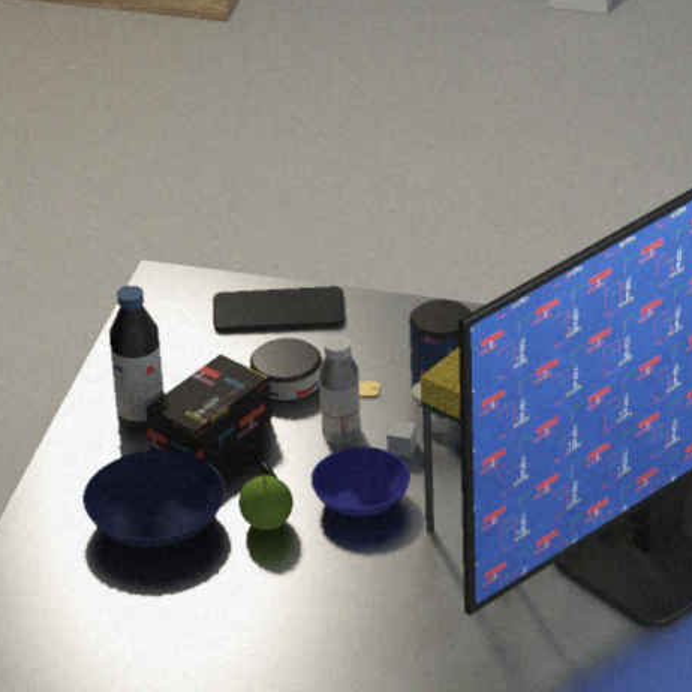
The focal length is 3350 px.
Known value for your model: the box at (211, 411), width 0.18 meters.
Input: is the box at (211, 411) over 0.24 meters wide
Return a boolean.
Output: false
